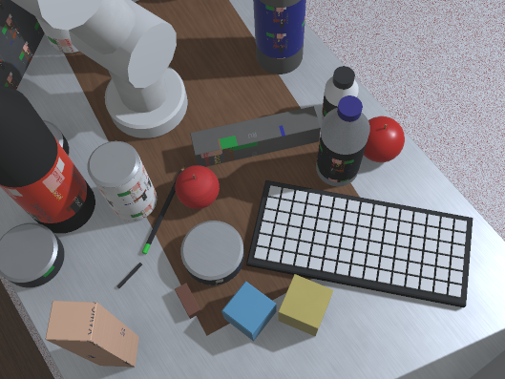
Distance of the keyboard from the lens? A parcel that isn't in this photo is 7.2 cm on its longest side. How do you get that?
Physical size ≈ 30.0 cm
Edge pixels: (255, 223), (469, 262)
Size in the image = √((469 - 255)² + (262 - 223)²) = 218 px
Focal length ≈ 570 px
Depth = focal length · physical size / size in the image = 570 · 30.0 / 218 = 78.4 cm
